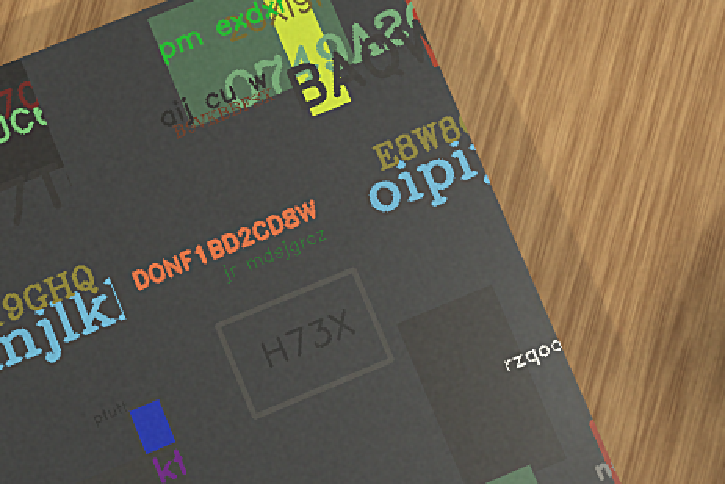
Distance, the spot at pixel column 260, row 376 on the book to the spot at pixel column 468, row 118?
85mm
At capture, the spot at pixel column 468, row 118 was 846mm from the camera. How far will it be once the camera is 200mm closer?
646mm
